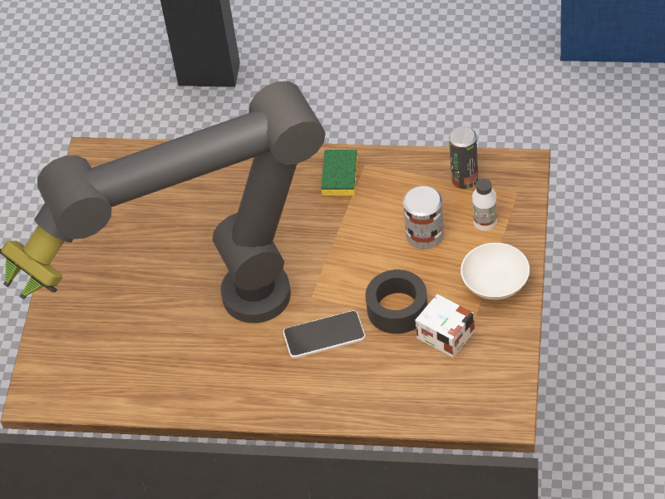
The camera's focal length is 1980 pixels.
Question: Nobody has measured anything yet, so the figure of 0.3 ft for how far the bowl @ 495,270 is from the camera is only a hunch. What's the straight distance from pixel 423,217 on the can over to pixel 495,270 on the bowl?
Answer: 0.6 ft

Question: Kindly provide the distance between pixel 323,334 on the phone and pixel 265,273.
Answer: 0.5 ft

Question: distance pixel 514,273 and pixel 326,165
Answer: 1.5 ft

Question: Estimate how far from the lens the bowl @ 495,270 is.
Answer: 12.3 ft

